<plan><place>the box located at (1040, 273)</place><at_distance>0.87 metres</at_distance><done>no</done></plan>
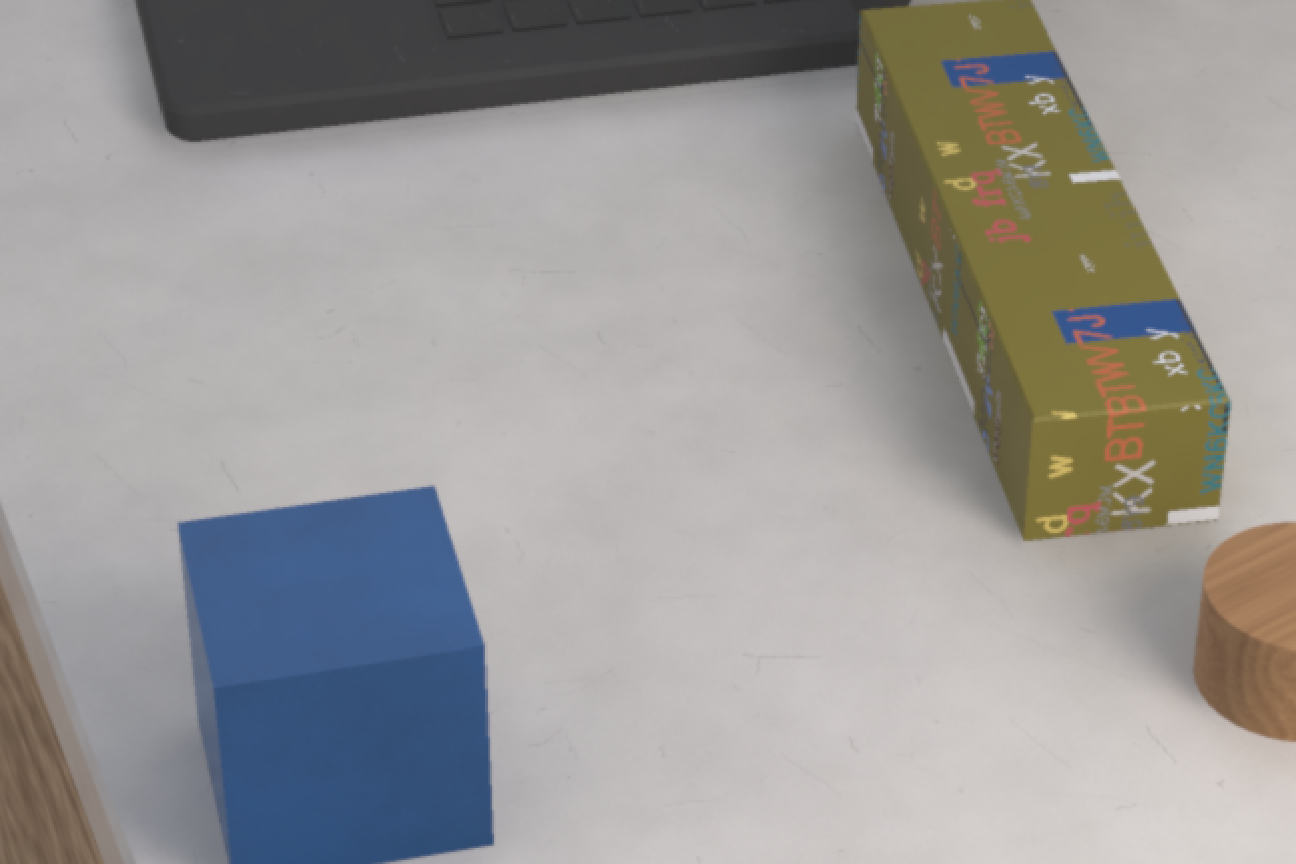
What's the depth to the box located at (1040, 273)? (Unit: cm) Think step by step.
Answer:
Real size: about 5.9 cm
Edges: (932, 308), (1143, 224)
Size in the image = sqrt((1143 - 932)^2 + (308 - 224)^2) = 227 px
Focal length: about 3640 px
Distance = focal length * real size / size in the image = 3640 * 5.9 / 227 = 94.6 cm
